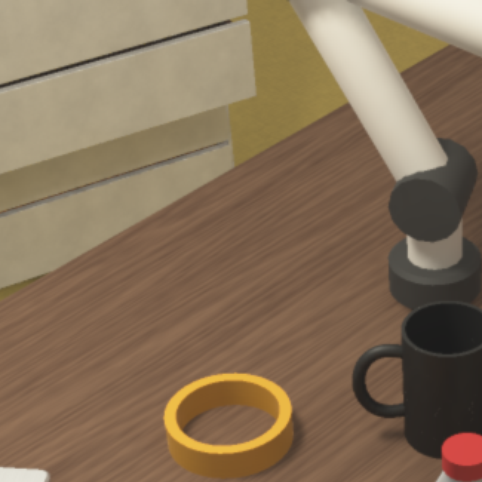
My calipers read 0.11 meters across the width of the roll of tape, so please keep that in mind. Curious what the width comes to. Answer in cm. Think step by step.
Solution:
Physical size = 11.0 cm (from the question)
Answer: 11.0 cm
